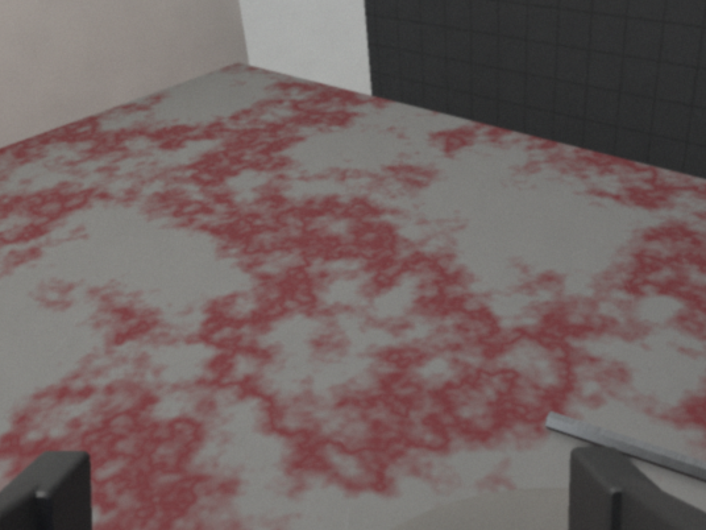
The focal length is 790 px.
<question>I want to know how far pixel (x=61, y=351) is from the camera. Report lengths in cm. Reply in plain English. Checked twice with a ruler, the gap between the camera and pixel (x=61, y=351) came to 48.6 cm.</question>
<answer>48.6cm, as you mentioned.</answer>
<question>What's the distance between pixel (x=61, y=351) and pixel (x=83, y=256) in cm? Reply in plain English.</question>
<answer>Straight line: 11.7cm.</answer>
